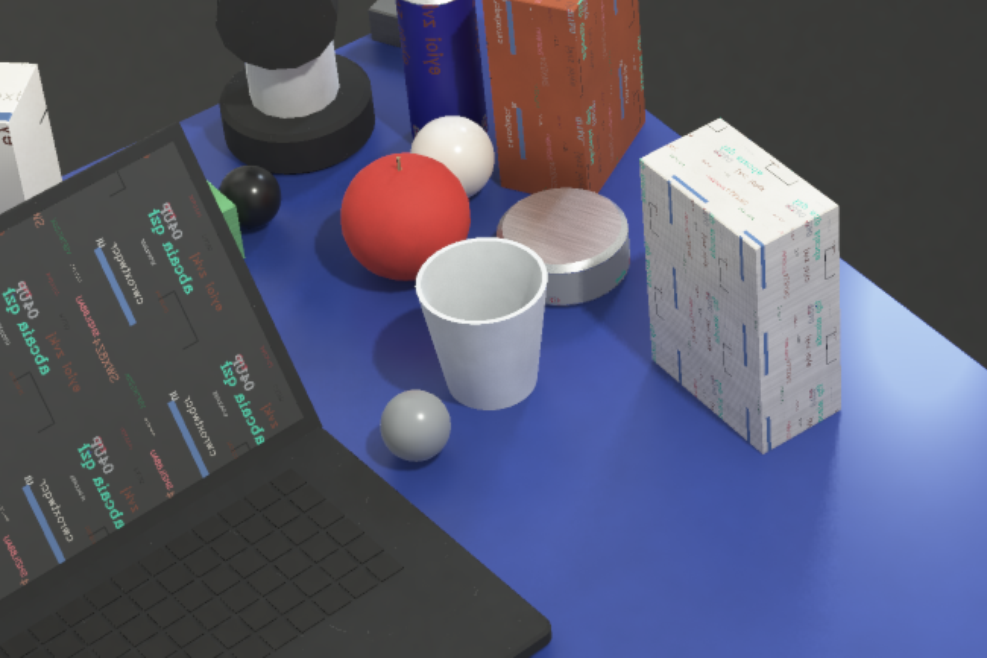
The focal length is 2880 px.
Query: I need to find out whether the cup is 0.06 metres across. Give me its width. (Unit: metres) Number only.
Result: 0.07
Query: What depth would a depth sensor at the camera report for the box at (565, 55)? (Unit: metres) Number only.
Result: 1.85
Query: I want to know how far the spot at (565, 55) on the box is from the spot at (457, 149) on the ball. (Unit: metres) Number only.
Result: 0.11
